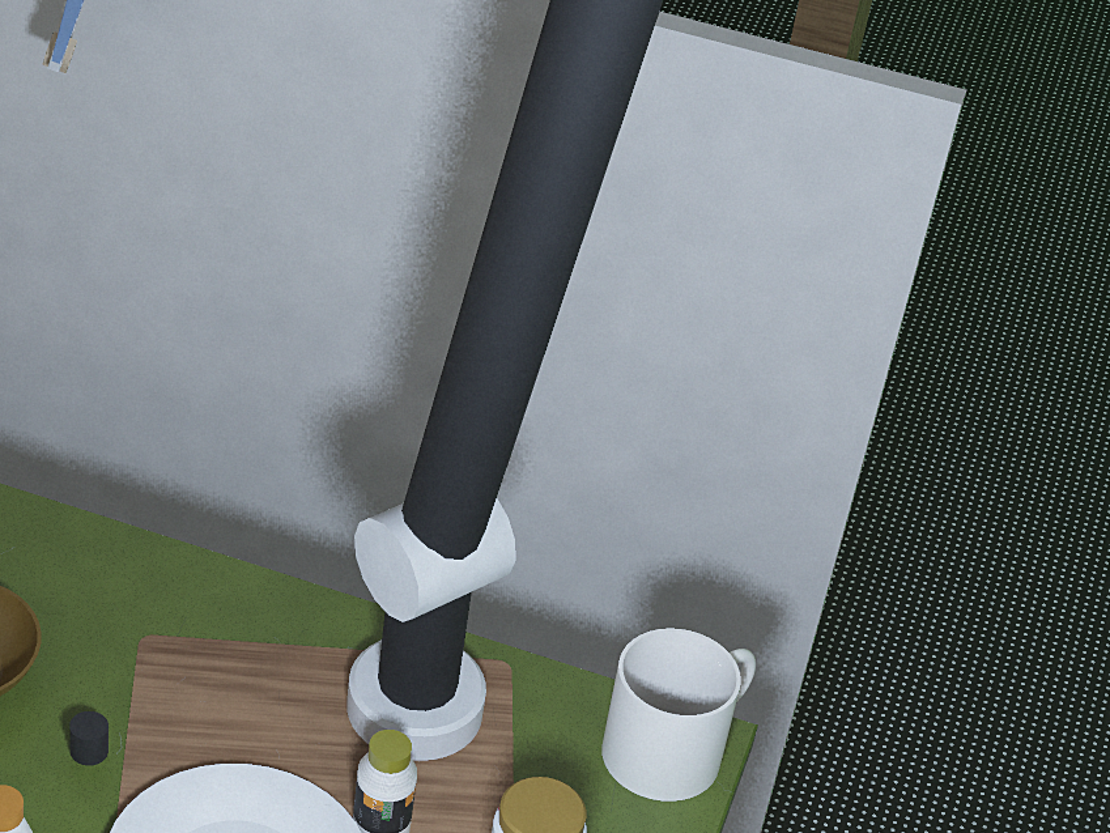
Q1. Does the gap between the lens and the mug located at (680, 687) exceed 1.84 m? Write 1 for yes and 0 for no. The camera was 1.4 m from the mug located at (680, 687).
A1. 0

